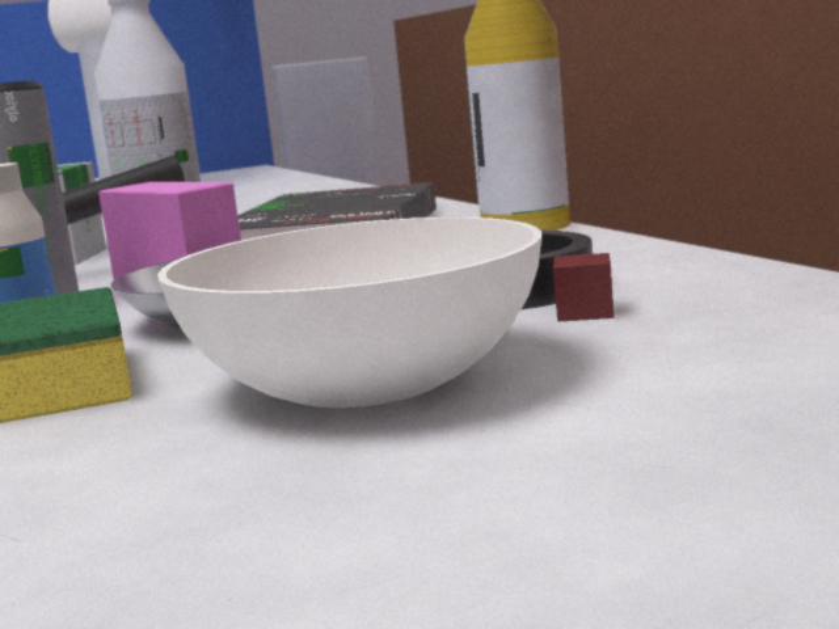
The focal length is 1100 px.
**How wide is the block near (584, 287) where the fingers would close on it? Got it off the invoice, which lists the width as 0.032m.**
0.032m

